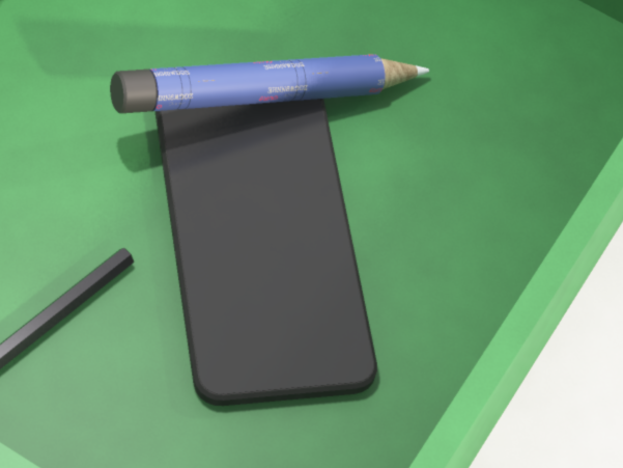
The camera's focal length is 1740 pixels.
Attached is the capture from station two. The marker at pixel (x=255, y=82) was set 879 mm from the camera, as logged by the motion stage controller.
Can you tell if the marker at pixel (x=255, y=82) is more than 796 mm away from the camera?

Yes

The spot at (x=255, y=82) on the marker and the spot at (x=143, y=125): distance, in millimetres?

67

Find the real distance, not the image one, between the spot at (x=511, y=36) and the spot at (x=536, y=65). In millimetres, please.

23

